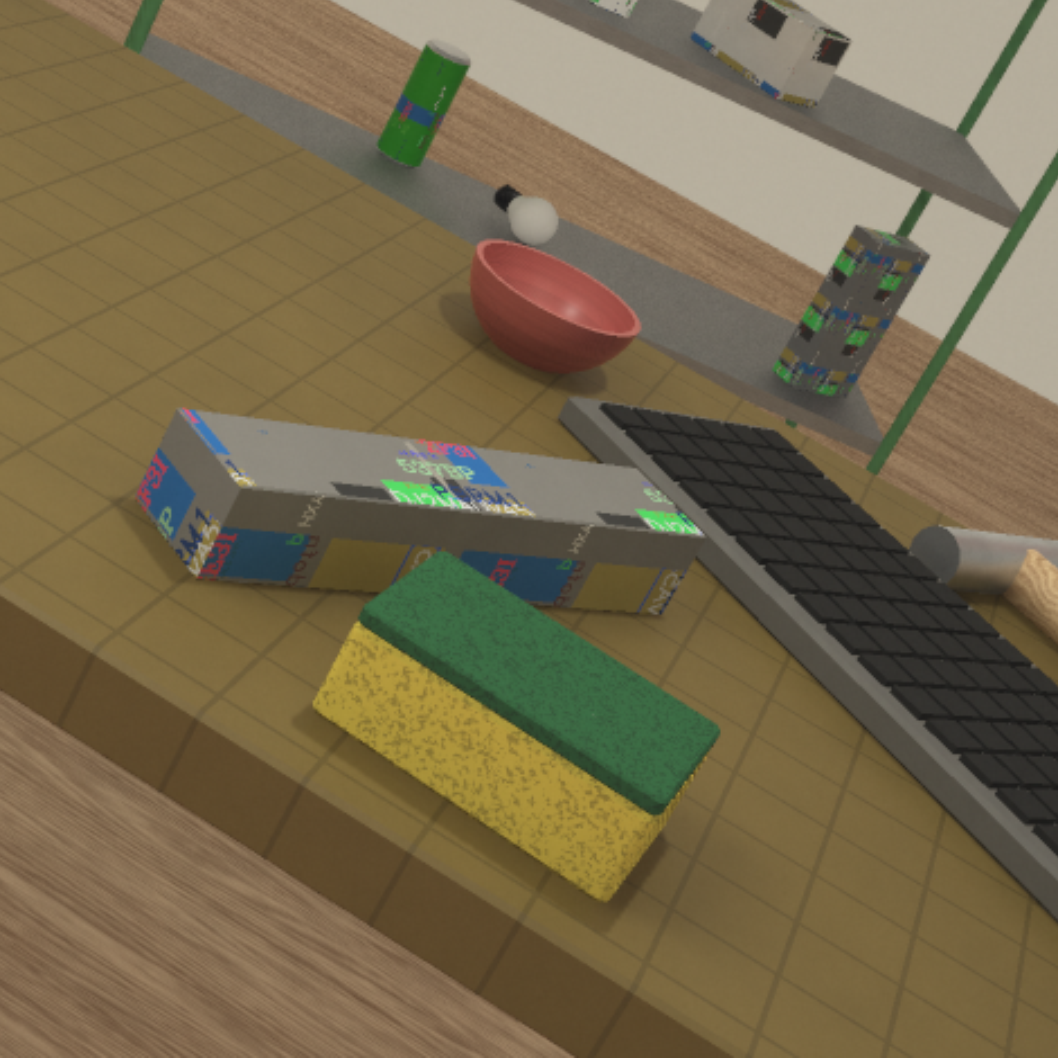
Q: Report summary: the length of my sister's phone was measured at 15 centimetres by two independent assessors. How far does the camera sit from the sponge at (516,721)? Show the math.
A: Actual span: about 10.5 cm
Edge pixels: (358, 614), (667, 820)
Span in the image = sqrt((667 - 358)^2 + (820 - 614)^2) = 371 px
Focal length: about 2430 px
Distance from the camera = focal length * actual span / span in the image = 2430 * 10.5 / 371 = 68.8 cm
